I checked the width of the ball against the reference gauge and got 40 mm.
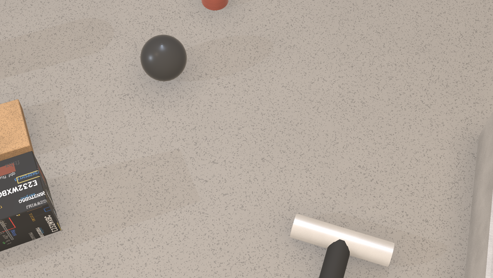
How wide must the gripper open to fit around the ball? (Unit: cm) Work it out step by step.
Actual size ≈ 4.0 cm (from the question)
There's nothing to calculate: the width is 4.0 cm.
